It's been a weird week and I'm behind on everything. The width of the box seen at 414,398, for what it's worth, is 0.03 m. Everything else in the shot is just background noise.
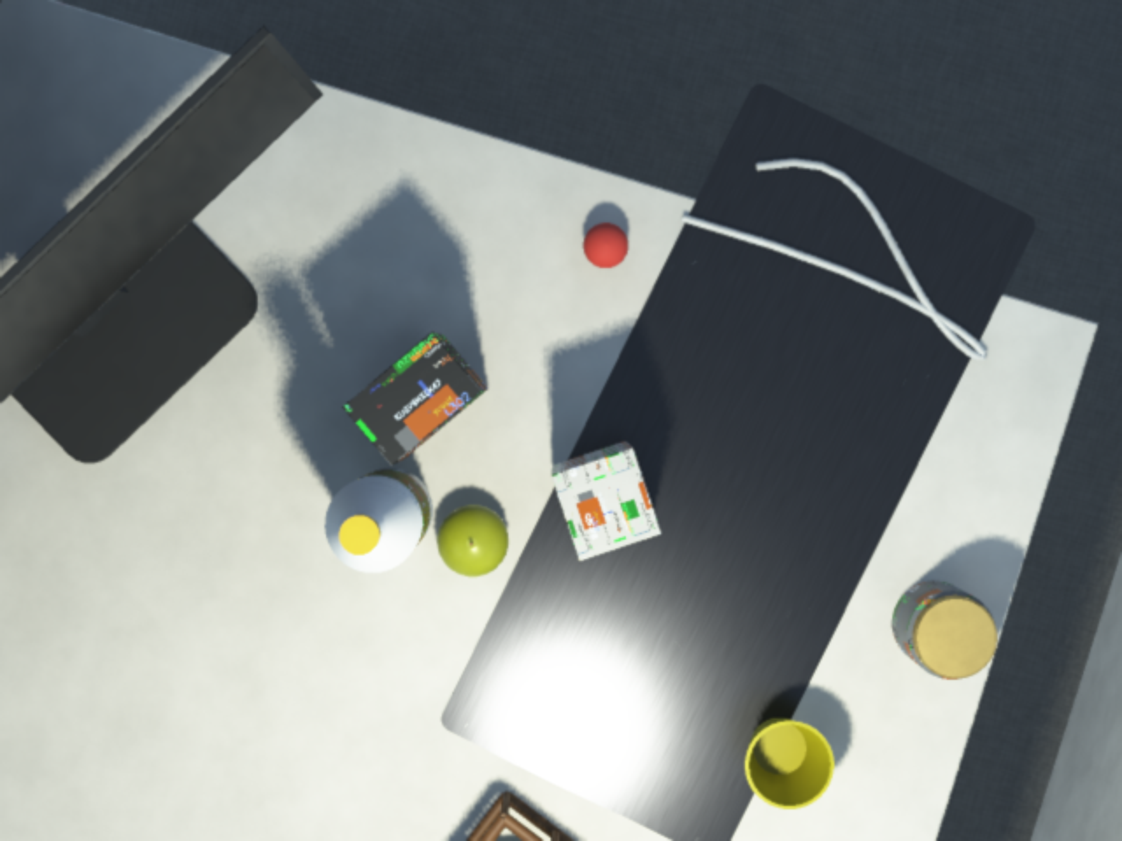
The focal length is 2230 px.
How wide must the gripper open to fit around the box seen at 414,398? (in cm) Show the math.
True size: about 3.0 cm, as given
No estimate is needed, so the answer is 3.0 cm.
